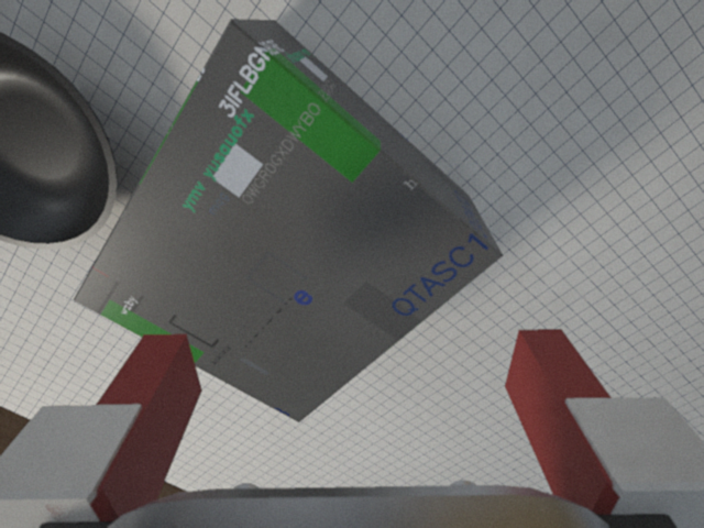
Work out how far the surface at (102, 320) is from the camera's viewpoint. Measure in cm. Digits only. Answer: 23.7
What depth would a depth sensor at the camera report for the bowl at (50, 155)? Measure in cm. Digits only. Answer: 18.1
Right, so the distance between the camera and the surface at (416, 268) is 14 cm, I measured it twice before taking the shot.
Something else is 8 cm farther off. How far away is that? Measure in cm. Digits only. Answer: 22
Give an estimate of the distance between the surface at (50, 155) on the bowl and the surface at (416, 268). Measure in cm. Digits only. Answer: 17.2
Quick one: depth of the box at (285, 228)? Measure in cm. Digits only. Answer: 13.4
